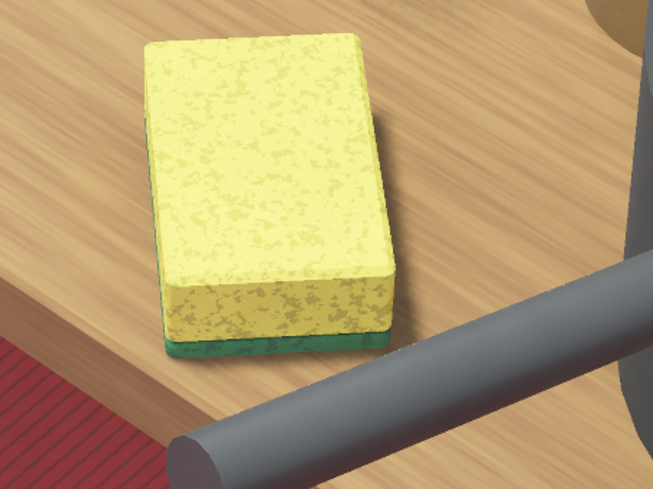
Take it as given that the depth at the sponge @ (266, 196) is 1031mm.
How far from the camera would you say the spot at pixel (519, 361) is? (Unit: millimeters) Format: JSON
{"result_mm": 859}
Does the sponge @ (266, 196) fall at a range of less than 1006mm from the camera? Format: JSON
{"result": false}
